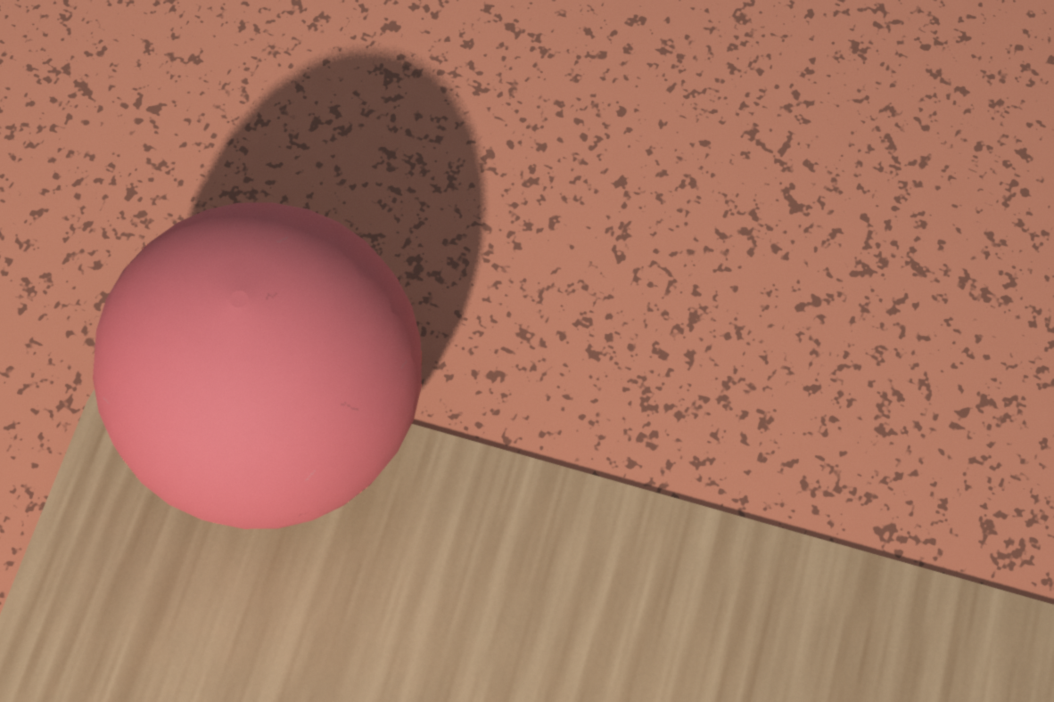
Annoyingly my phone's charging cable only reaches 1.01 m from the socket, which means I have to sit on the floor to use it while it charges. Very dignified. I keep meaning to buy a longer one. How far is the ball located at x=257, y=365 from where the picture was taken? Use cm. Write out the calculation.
Physical size ≈ 5.4 cm
Endpoints: (94, 365), (421, 365)
Size in pixels = 421 - 94 = 327 px
Focal length ≈ 1620 px
Distance = focal length × physical size / size in pixels = 1620 × 5.4 / 327 = 26.8 cm
